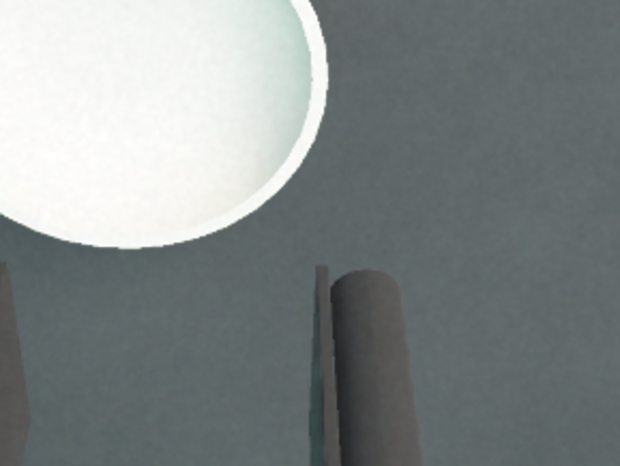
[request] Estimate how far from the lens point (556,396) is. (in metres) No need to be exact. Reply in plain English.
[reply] It's roughly 0.34 m from the lens.
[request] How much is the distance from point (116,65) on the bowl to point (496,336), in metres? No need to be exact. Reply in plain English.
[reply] approx 0.12 m
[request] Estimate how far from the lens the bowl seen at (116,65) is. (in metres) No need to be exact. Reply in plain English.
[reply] The bowl seen at (116,65) sits about 0.27 m away.
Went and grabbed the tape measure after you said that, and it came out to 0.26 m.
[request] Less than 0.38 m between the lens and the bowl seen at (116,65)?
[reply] Yes.
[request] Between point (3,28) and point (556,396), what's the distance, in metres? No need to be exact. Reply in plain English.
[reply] Straight line: 0.17 m.
